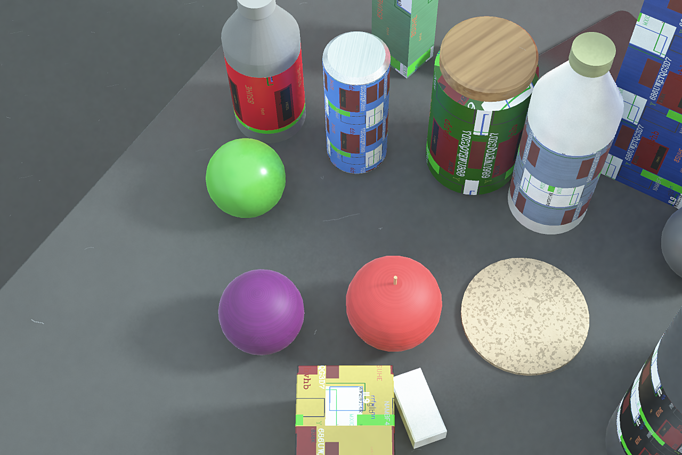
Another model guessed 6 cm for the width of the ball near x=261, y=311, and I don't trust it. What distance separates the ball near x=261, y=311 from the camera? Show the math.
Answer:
Physical size ≈ 6.5 cm
Opposite edges: (220, 325), (302, 298)
Size in pixels = sqrt((302 - 220)^2 + (325 - 298)^2) = 86 px
Focal length ≈ 1020 px
Depth = focal length * physical size / size in pixels = 1020 * 6.5 / 86 = 77.1 cm
